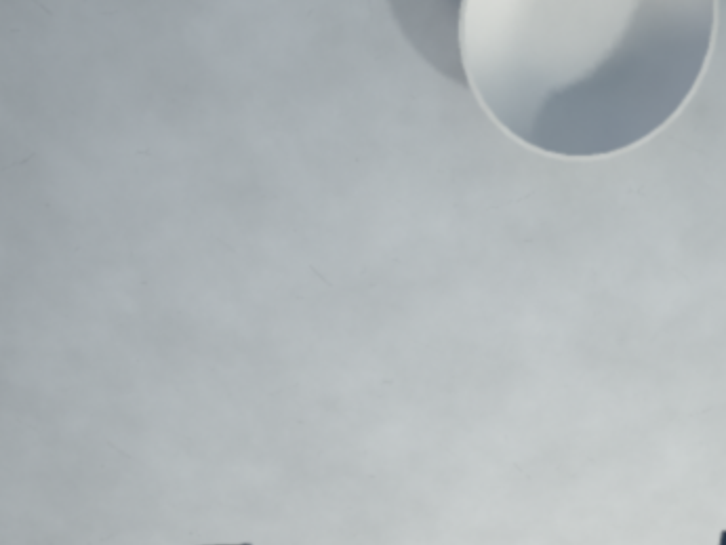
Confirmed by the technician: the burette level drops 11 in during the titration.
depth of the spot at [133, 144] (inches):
16
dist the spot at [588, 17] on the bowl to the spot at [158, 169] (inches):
10
